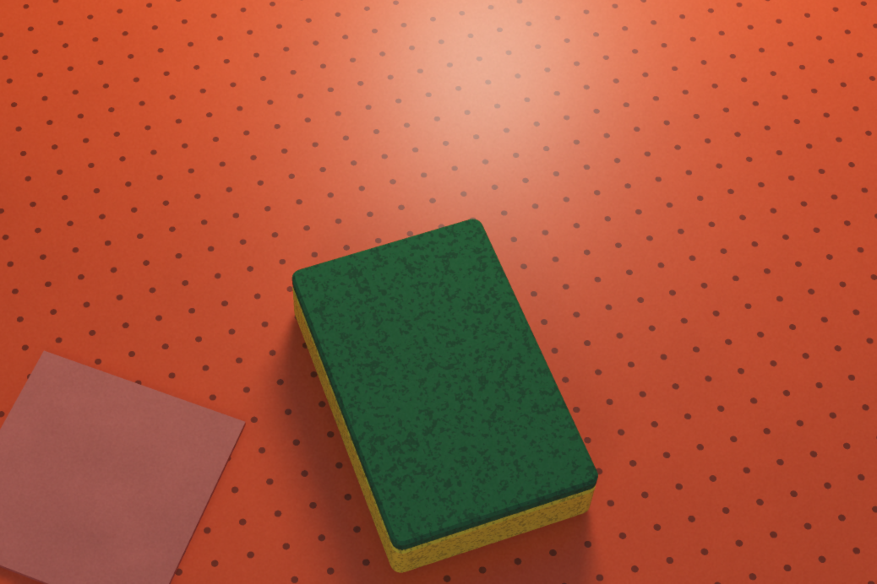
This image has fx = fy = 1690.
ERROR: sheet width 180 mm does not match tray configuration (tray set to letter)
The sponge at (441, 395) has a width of 74 mm.
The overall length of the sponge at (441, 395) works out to 112 mm.
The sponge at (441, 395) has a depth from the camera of 567 mm.
